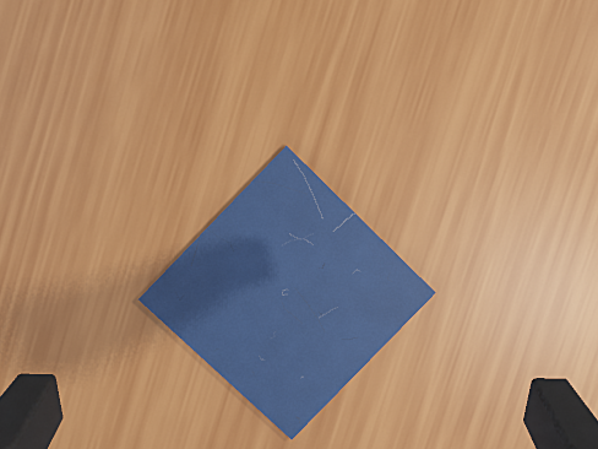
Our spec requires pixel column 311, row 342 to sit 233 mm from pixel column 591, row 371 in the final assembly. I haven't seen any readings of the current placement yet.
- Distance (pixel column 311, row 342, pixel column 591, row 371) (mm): 105
